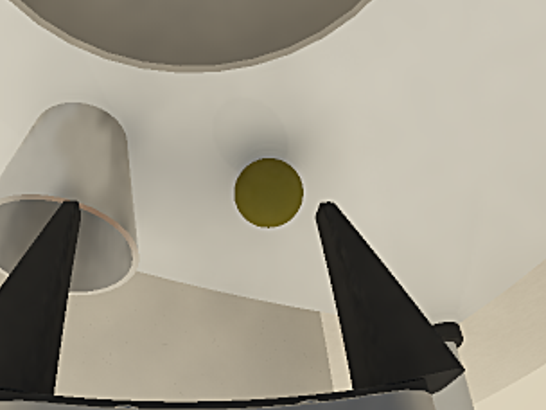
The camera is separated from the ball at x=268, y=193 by 248 mm.
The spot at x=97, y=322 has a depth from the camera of 538 mm.
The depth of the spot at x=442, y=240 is 377 mm.
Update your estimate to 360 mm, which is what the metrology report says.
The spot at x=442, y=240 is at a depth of 360 mm.
